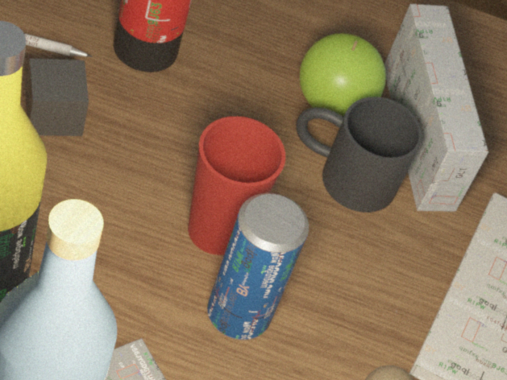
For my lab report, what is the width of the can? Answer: roughly 51 mm
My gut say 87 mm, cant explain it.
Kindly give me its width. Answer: roughly 51 mm
